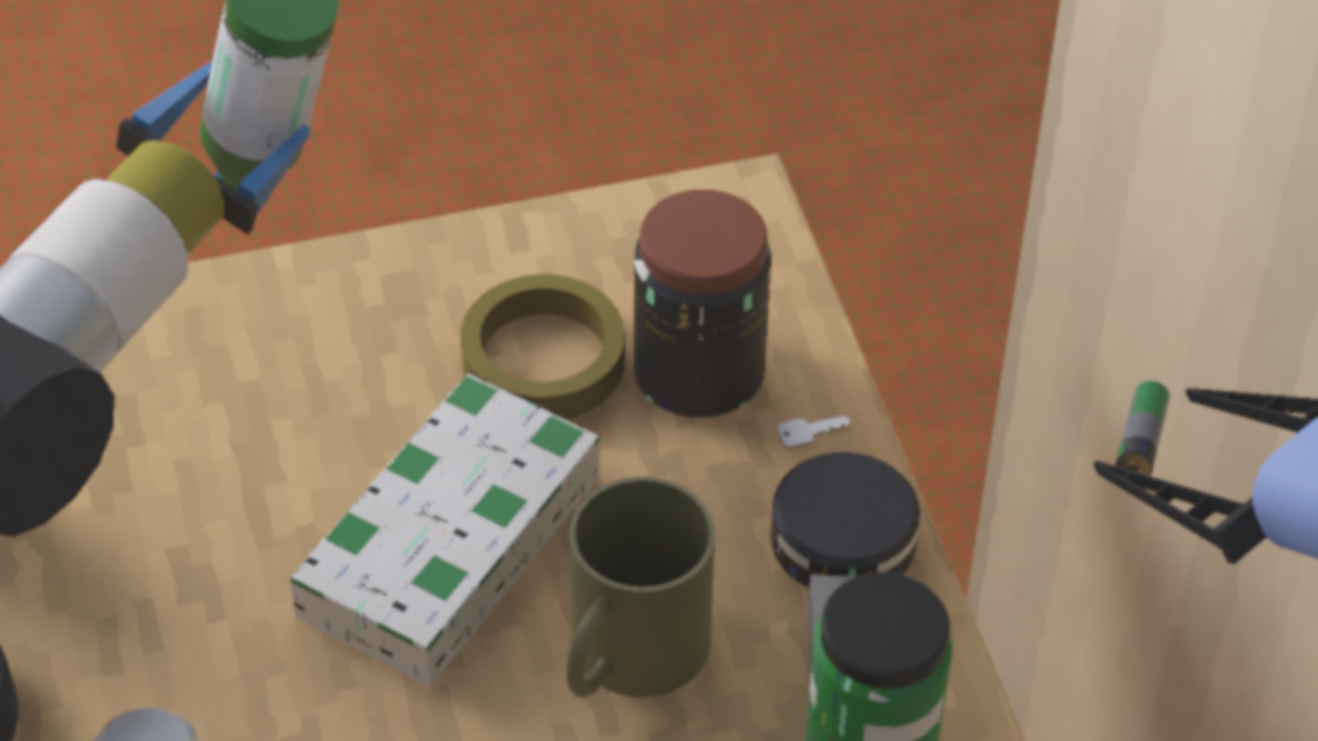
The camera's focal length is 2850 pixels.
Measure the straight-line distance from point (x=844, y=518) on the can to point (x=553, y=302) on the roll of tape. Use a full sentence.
The 3D distance between point (x=844, y=518) on the can and point (x=553, y=302) on the roll of tape comes to 25 cm.

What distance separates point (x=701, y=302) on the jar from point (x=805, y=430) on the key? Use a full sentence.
The vector from point (x=701, y=302) on the jar to point (x=805, y=430) on the key has a length of 12 cm.

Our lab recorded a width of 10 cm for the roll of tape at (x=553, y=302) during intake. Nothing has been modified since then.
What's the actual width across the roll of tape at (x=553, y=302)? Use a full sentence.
For the roll of tape at (x=553, y=302), the width is 10 cm.

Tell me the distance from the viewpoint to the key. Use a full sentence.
The z-distance from the camera to the key is 164 cm.

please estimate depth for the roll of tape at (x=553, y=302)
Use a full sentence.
The range from the camera to the roll of tape at (x=553, y=302) is 169 cm.

